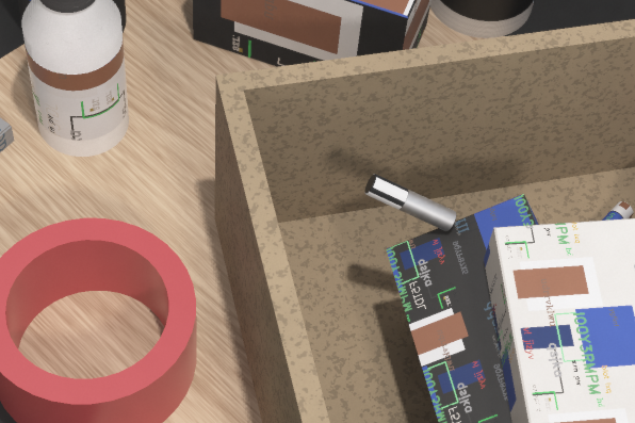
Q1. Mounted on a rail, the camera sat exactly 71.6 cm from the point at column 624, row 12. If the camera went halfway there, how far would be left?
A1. 35.8 cm.

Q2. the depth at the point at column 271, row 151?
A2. 58 cm.

